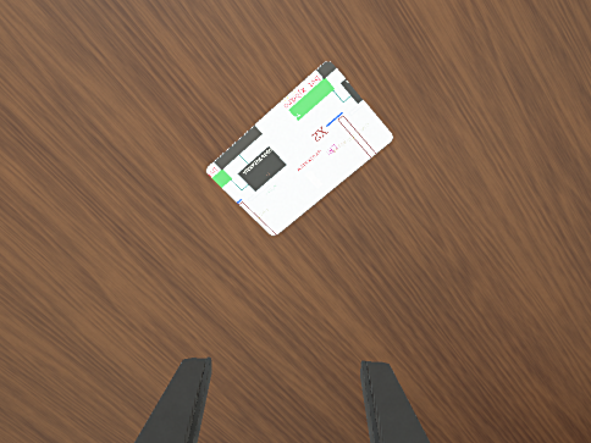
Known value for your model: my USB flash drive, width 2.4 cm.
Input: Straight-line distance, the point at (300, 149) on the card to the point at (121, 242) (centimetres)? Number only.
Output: 11.3
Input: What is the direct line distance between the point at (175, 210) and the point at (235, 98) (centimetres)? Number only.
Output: 7.1
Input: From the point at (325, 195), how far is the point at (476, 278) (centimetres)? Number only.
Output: 10.8
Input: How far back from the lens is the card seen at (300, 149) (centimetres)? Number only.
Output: 28.7
